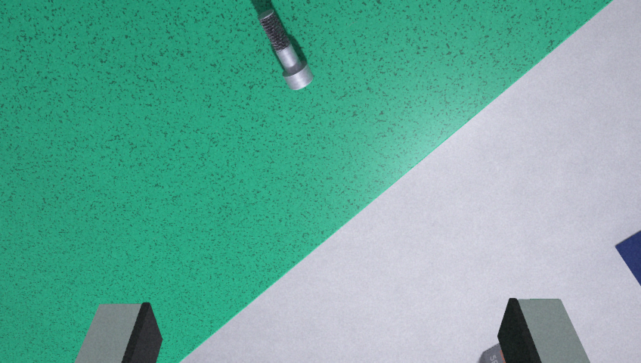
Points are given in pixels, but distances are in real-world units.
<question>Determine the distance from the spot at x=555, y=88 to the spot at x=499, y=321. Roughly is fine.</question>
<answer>About 0.74 metres</answer>
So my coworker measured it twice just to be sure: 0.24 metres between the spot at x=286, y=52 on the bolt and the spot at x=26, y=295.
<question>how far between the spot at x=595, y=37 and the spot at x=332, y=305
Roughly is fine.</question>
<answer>About 0.89 metres</answer>
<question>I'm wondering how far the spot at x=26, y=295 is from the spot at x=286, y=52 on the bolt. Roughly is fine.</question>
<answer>0.24 metres</answer>
